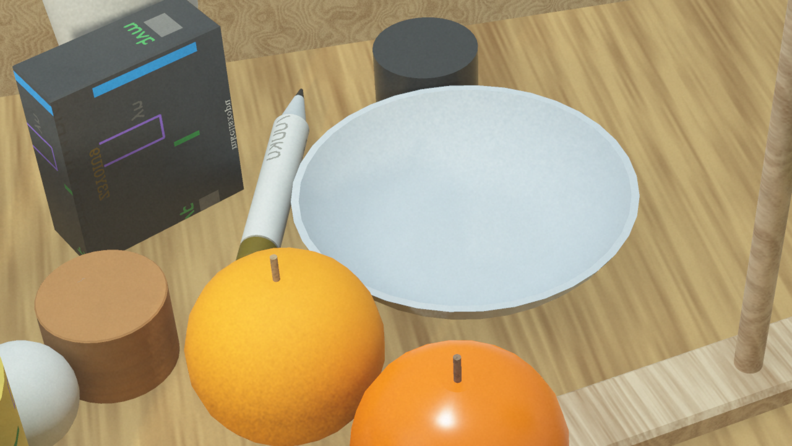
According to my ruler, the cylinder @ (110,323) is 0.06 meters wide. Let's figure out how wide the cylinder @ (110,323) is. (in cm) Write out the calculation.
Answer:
Physical span ~ 6.0 cm (from the question)
Answer: 6.0 cm
